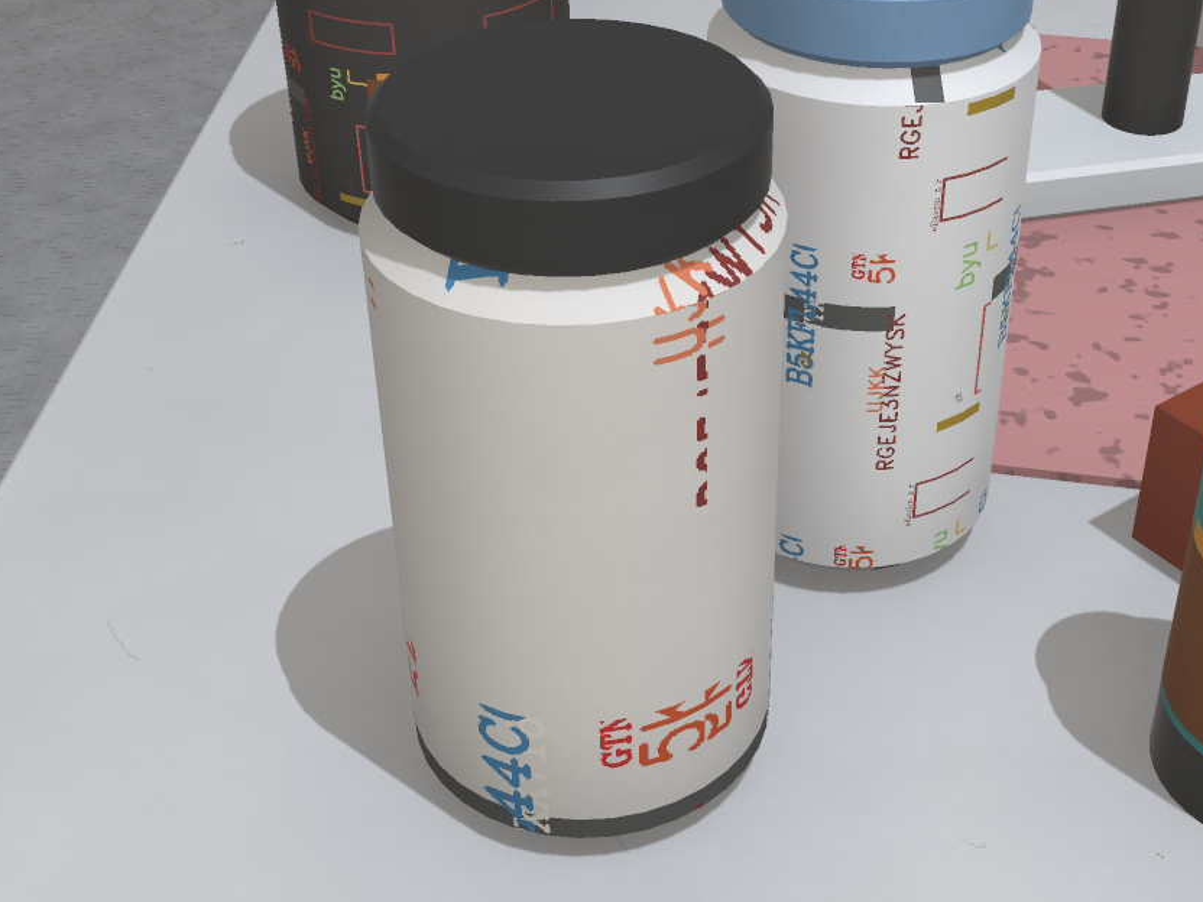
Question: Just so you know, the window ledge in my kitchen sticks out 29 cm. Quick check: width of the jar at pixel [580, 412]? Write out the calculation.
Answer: Distance from the camera ≈ 27.0 cm
Edge pixels: (382, 428), (778, 428)
Size in pixels = 778 - 382 = 396 px
Focal length ≈ 1730 px
True size = distance from the camera · size in pixels / focal length = 27.0 · 396 / 1730 = 6.2 cm
